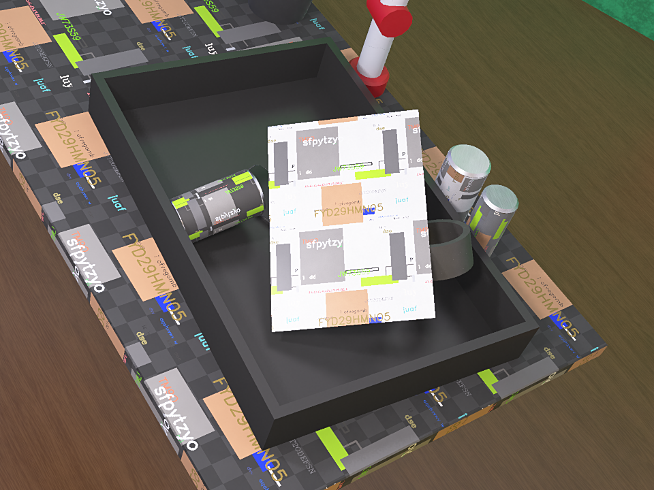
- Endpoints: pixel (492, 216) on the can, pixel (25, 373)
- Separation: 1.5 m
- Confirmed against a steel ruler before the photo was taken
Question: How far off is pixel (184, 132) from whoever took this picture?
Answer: Around 1.79 m.

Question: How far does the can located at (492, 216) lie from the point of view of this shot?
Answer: Around 1.64 m.

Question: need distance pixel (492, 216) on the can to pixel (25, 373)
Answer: 1.5 m.

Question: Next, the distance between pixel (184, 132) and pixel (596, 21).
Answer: Around 3.02 m.

